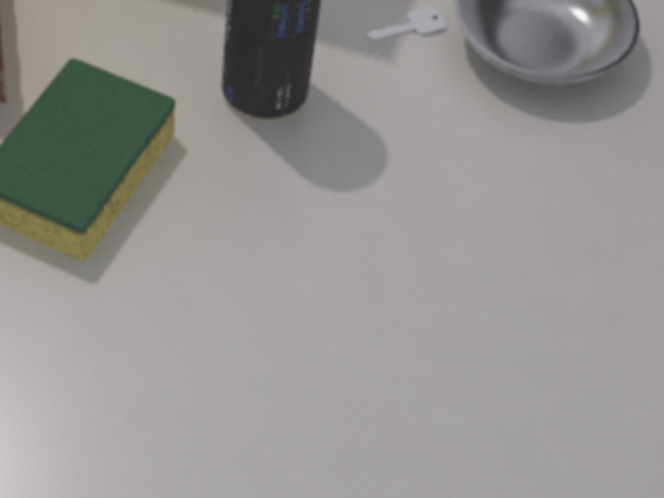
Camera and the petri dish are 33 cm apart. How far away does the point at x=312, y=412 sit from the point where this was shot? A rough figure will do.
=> 75 cm
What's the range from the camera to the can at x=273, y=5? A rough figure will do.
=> 79 cm
